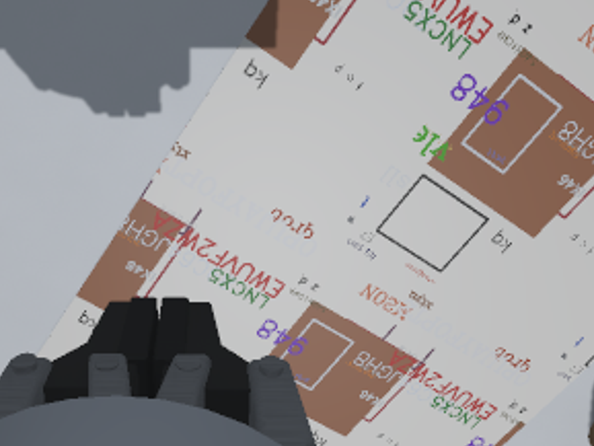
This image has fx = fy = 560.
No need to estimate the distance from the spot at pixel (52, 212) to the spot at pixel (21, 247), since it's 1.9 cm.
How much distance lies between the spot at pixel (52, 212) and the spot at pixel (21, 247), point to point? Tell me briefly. I'll go with the given 1.9 cm.
